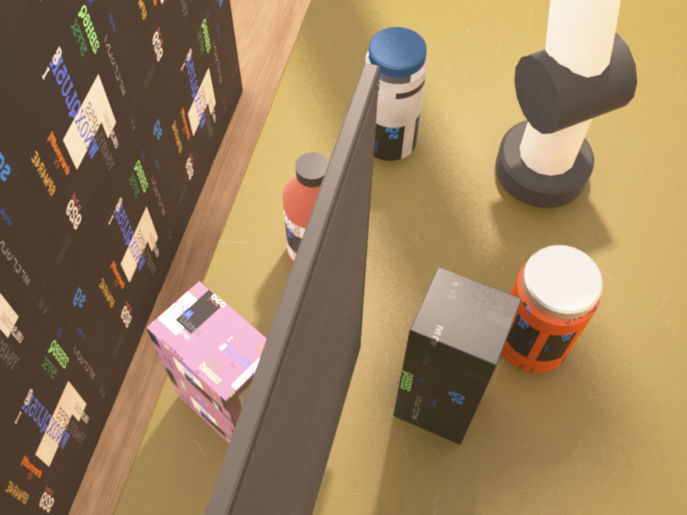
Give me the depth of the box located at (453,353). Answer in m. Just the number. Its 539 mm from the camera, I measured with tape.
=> 0.539
